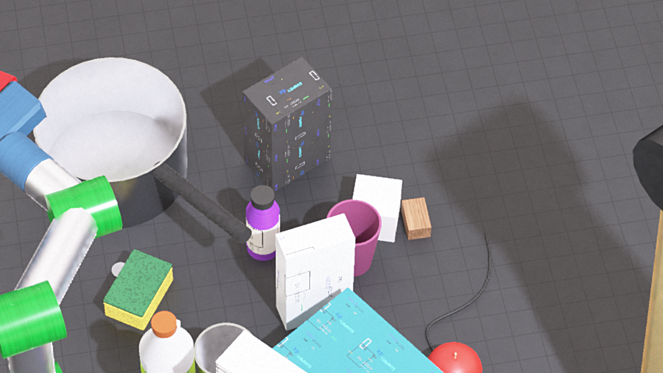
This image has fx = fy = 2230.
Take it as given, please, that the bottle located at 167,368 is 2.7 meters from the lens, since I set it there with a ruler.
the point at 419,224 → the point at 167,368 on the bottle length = 0.4 meters
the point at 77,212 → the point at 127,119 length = 0.6 meters
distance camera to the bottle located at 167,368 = 2.7 meters
